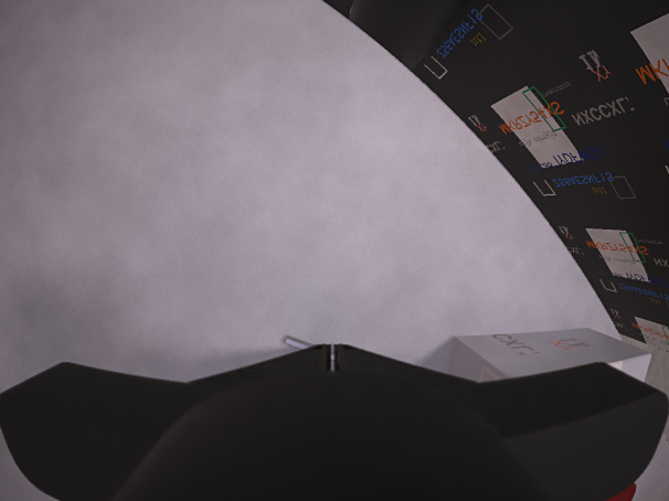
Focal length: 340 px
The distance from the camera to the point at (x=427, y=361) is 142 mm.
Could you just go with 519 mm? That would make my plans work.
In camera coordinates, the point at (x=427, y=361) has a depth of 142 mm.
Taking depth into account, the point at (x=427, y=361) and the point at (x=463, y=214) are 66 mm apart.
